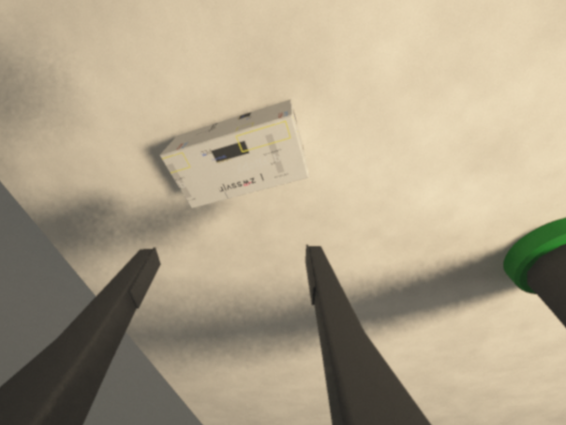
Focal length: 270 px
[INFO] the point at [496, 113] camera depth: 0.197 m.
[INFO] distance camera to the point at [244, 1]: 0.16 m.
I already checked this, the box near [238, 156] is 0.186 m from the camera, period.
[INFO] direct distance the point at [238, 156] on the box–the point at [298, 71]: 0.073 m.
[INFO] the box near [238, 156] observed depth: 0.186 m.
